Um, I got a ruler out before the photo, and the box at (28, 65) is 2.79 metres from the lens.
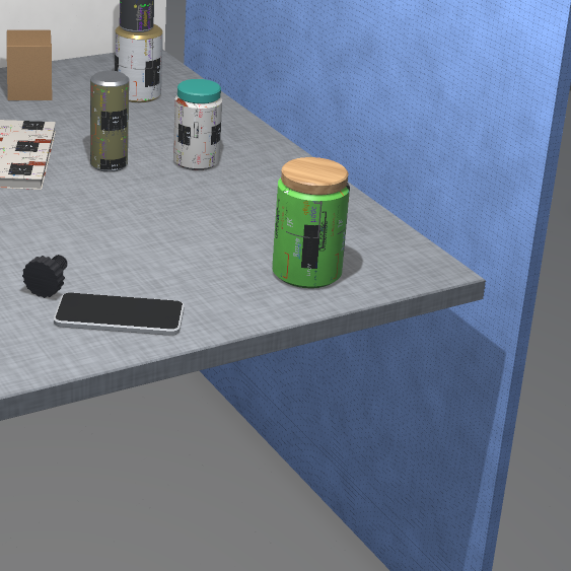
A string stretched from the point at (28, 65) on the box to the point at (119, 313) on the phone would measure 0.86 metres.
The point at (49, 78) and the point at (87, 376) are 1 metre apart.
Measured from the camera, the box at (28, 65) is 2.79 metres away.
